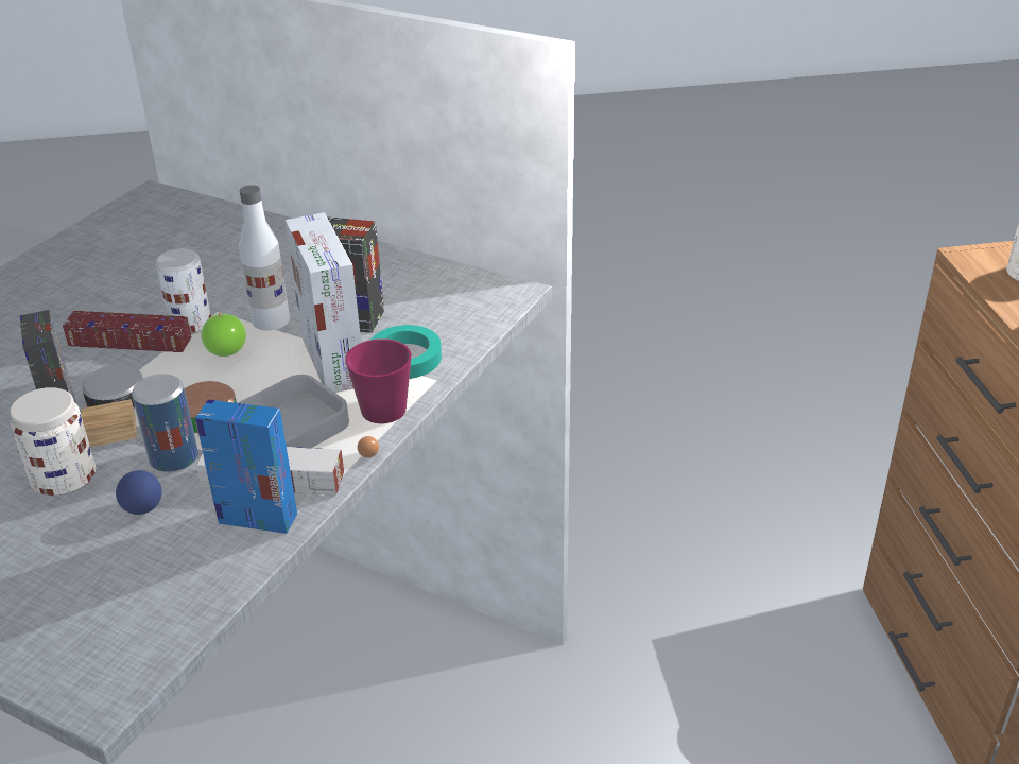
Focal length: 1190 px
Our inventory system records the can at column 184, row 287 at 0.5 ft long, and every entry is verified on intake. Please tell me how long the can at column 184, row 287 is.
0.5 ft
